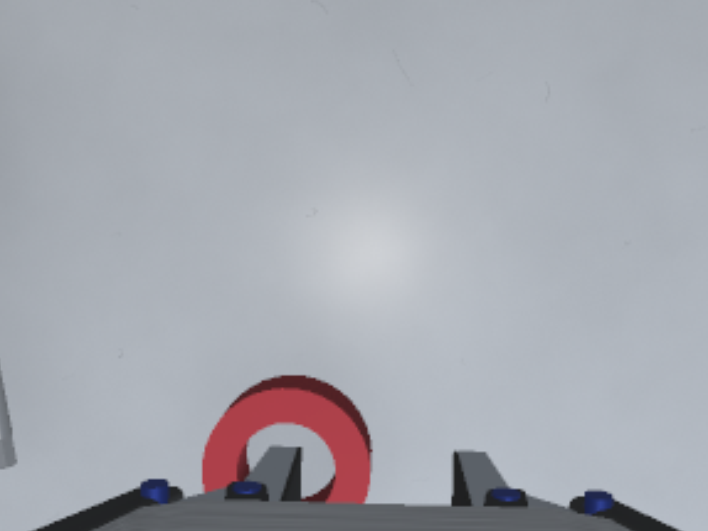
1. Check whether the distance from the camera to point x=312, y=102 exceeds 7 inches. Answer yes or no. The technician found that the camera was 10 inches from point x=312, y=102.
yes
